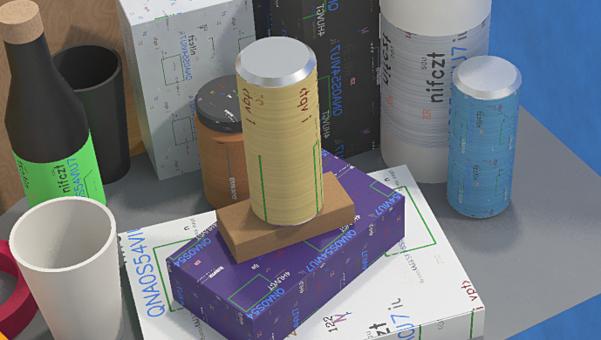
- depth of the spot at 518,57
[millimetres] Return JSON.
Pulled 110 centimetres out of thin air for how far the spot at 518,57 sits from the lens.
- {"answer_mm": 1459}
